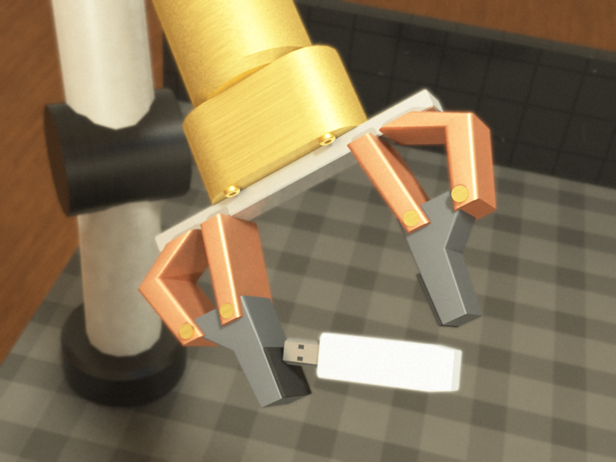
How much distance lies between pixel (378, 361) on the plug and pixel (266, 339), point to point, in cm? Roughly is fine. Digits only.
4

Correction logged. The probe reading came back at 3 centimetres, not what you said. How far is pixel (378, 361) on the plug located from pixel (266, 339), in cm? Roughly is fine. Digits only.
3

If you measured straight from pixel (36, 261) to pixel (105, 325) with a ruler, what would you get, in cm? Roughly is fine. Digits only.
92

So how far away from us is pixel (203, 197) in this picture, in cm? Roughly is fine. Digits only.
70

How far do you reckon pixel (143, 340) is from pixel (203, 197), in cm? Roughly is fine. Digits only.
19

